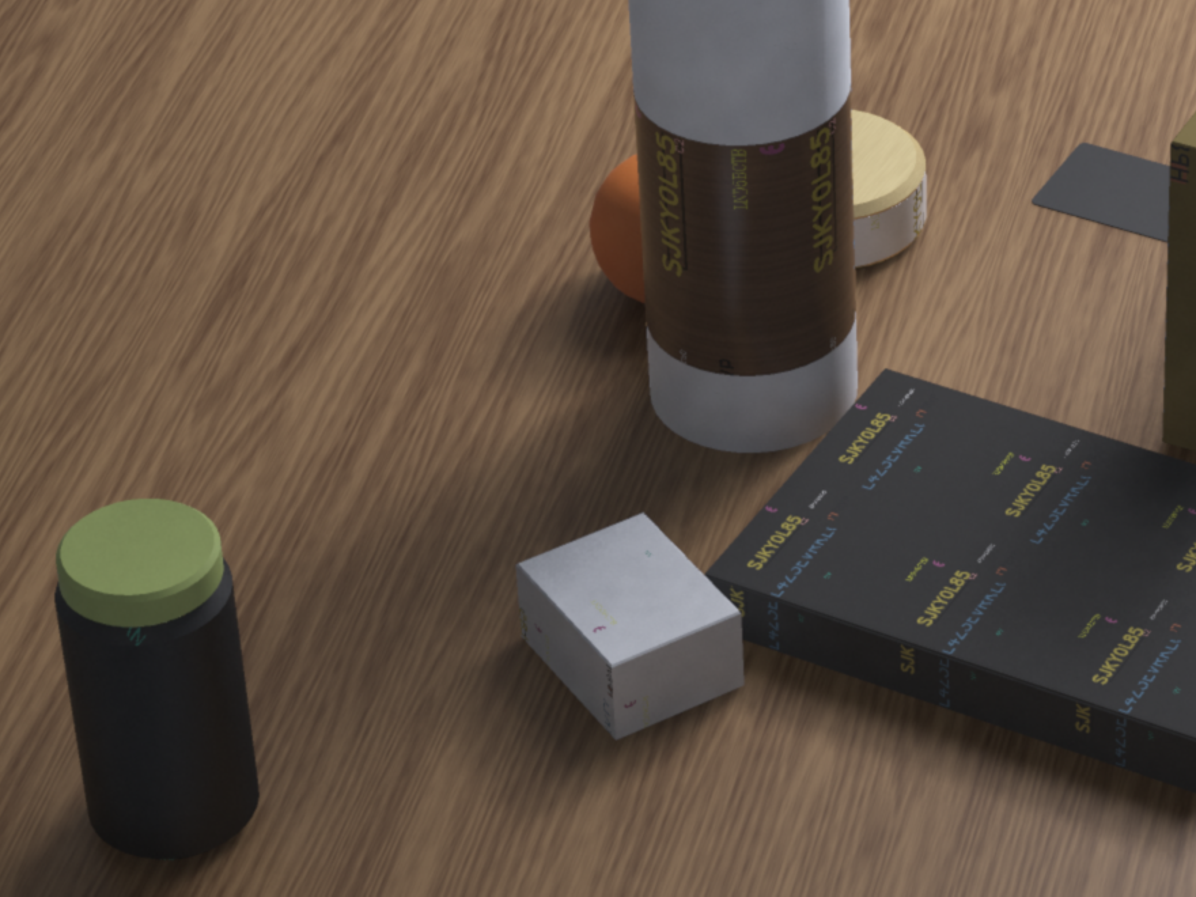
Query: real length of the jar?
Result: 0.14 metres.
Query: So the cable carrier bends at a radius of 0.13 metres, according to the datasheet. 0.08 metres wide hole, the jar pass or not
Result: Yes.
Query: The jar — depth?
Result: I'd say 1.69 metres.
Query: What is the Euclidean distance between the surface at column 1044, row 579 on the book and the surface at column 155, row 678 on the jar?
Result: Roughly 0.36 metres.
